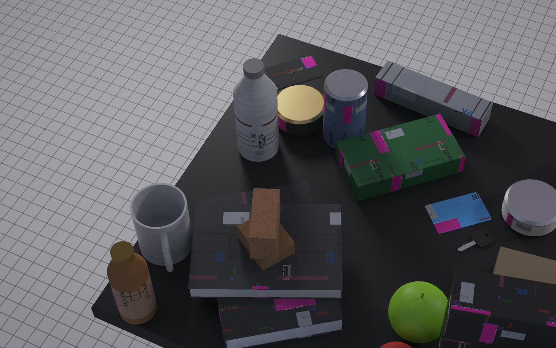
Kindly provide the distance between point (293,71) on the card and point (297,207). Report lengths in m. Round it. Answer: About 0.3 meters.
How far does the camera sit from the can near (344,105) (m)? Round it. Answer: About 1.4 meters.
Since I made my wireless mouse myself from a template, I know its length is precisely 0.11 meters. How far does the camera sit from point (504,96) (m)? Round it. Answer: About 2.5 meters.
